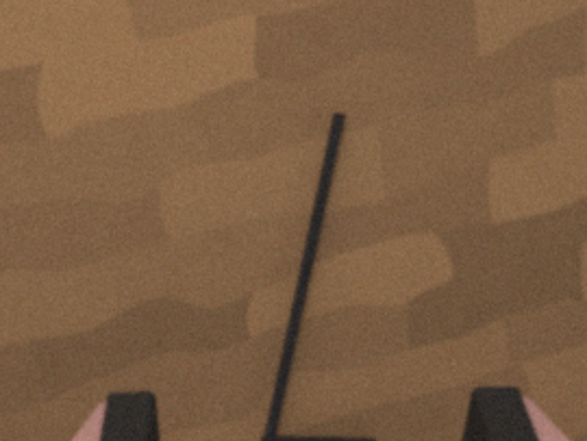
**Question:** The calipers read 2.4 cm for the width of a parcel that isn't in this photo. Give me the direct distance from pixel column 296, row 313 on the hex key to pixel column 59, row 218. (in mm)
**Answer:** 60

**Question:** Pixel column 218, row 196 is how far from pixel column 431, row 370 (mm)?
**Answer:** 76

